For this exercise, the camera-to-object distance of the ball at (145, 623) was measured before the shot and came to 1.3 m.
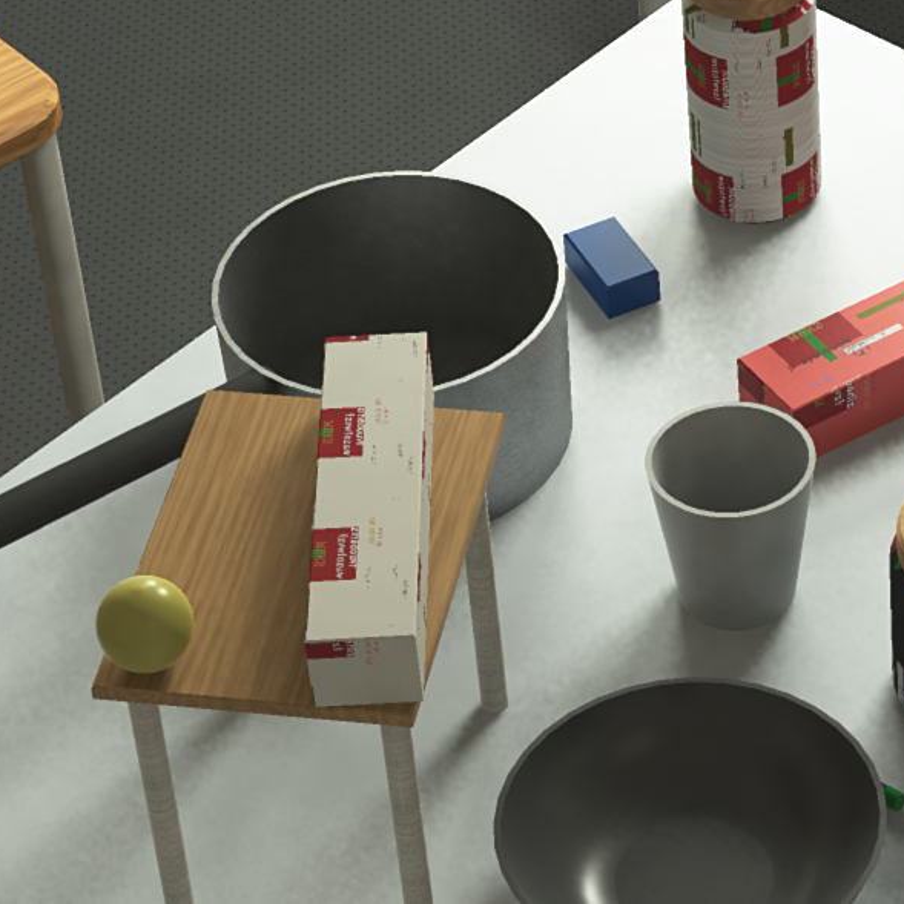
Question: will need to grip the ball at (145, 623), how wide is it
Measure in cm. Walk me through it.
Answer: Distance from the camera = 130.0 cm, as given
Edges: (95, 624), (192, 624)
Size in pixels = 192 − 95 = 97 px
Focal length ≈ 4240 px
True size = distance from the camera × size in pixels ÷ focal length = 130.0 × 97 ÷ 4240 = 3.0 cm
